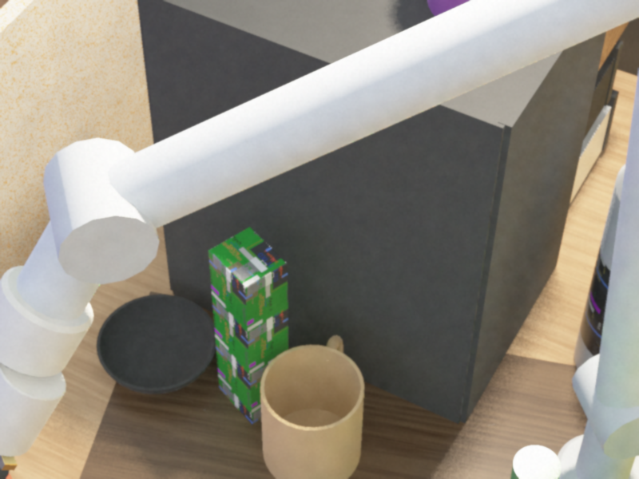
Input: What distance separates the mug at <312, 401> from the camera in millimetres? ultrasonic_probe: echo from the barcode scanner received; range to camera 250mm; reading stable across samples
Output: 1258mm.
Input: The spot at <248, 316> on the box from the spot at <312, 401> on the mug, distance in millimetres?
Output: 155mm.
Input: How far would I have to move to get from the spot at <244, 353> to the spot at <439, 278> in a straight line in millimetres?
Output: 182mm.
